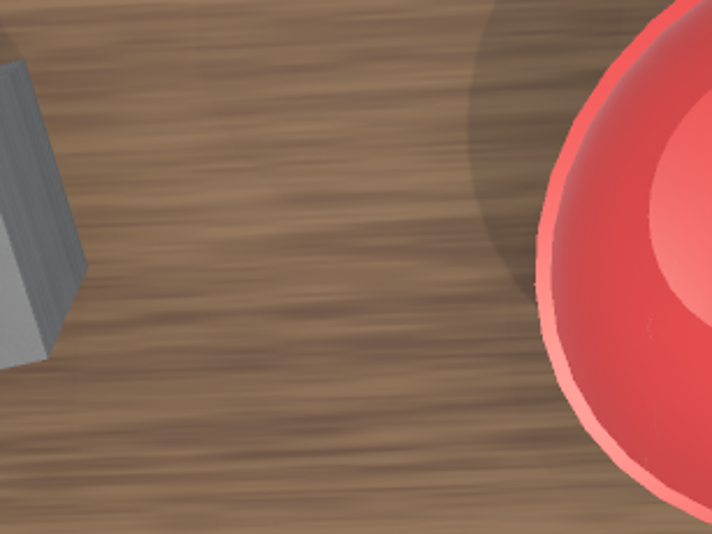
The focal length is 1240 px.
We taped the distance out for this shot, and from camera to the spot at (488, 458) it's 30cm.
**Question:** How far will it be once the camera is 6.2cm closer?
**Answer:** 23.8cm

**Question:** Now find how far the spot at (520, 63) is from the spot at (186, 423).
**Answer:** about 11.3cm

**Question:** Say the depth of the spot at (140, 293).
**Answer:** about 28.1cm

